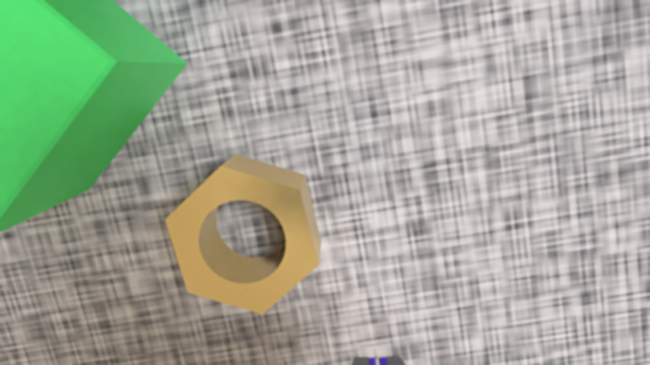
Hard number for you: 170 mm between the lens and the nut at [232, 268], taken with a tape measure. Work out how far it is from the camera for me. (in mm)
That's 170 mm.
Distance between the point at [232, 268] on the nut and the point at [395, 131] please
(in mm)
Straight line: 71 mm.
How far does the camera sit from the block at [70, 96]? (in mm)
116 mm.
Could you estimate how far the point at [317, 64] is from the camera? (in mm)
The camera is 168 mm from the point at [317, 64].
